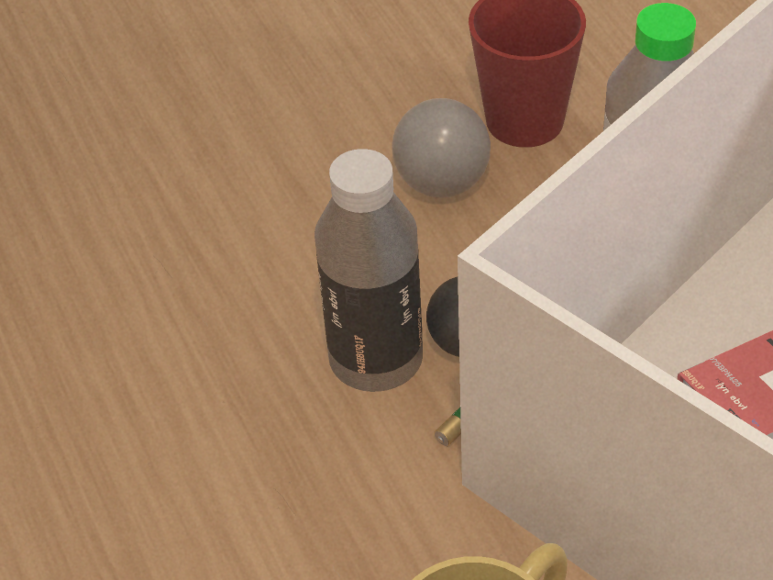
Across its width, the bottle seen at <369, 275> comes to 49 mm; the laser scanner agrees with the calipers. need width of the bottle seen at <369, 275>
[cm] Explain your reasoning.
Real span = 4.9 cm (given)
So the width is 4.9 cm.
